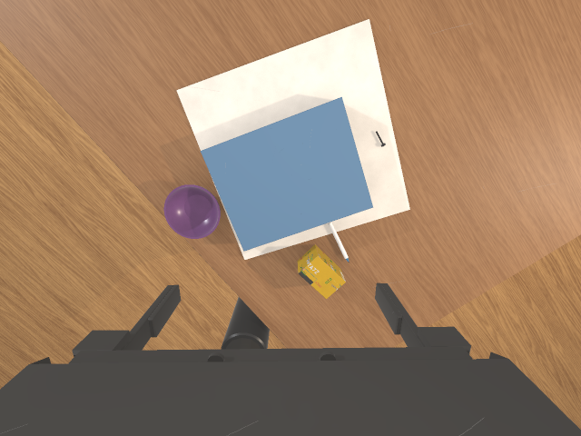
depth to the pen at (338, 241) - 47.2 cm.
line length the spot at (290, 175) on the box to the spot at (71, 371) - 35.9 cm.
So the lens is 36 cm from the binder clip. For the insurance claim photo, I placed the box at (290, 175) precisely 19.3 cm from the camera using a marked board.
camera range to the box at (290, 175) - 19.3 cm.
